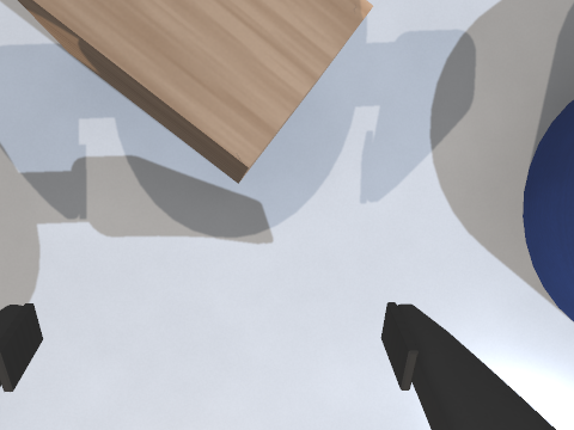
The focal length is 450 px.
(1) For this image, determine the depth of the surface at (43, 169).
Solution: About 6.1 inches
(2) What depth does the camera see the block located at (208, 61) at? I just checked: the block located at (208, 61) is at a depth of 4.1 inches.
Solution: 4.1 inches
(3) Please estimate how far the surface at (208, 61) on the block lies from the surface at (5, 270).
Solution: About 4.7 inches
